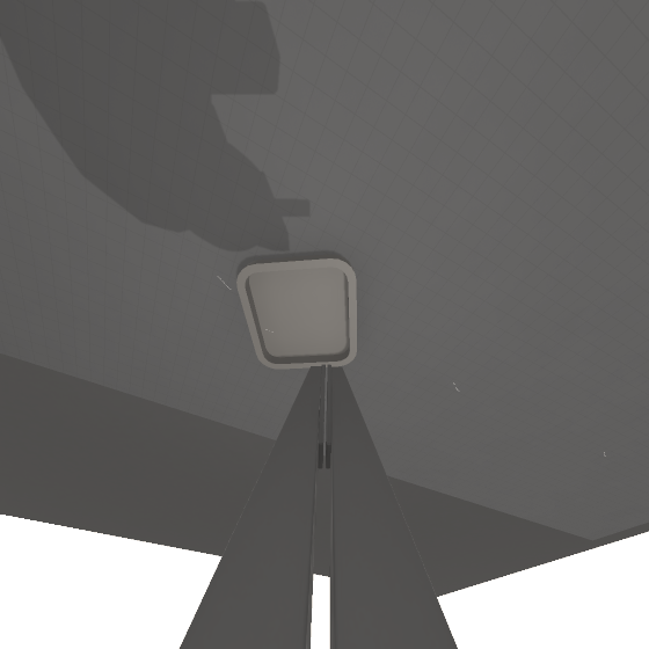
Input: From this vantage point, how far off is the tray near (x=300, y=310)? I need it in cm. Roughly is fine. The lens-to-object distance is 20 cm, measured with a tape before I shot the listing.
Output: 20 cm.
